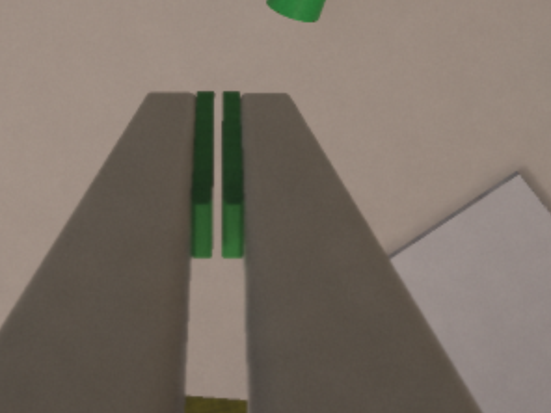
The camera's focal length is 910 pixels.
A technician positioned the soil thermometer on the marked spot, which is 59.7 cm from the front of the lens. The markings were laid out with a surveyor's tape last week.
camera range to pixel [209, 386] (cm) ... 30.5
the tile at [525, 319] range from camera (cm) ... 29.9
